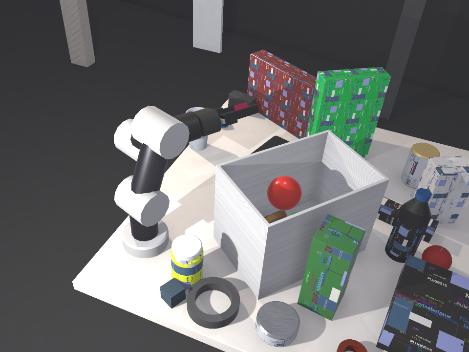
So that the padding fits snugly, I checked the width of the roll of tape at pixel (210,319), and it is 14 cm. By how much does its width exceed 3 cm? That would be 11 cm.
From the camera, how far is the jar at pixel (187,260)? 121.9 cm from the camera.
